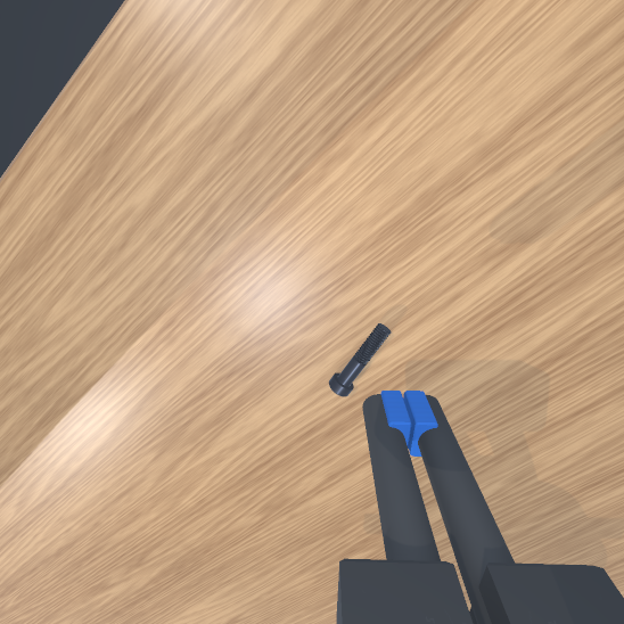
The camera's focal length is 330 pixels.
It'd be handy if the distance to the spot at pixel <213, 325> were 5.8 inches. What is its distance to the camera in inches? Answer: 6.6 inches
